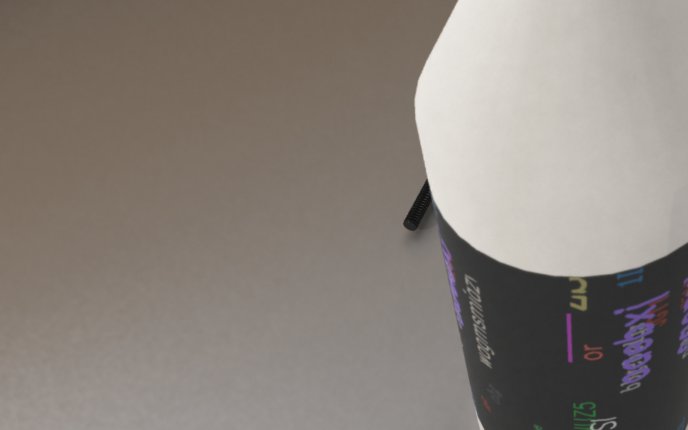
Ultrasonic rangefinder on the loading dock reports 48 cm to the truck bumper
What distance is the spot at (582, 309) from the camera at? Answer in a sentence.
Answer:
Measured from the camera, the spot at (582, 309) is 22.1 cm away.
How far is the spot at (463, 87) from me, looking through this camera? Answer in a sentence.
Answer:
In camera coordinates, the spot at (463, 87) has a depth of 19.8 cm.
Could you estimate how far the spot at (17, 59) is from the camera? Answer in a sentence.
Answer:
Seen from the camera, the spot at (17, 59) lies at a depth of 50.7 cm.
